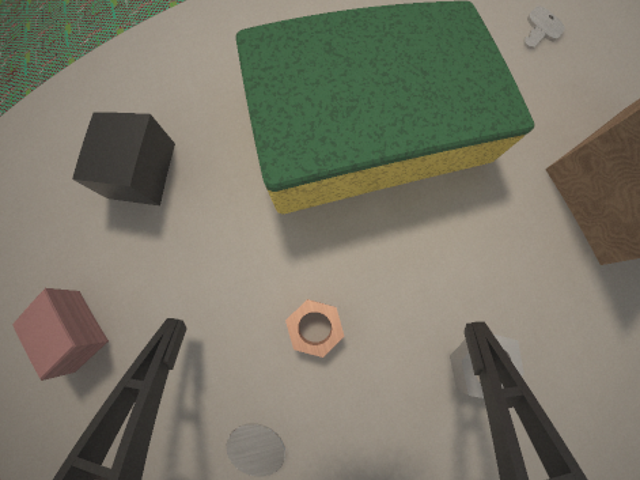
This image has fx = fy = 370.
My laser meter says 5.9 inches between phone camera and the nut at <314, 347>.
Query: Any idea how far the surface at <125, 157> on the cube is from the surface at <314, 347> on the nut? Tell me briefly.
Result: Straight line: 4.5 inches.
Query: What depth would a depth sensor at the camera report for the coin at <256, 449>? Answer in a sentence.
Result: That's 5.9 inches.
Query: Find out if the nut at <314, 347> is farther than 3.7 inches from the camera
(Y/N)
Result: Y
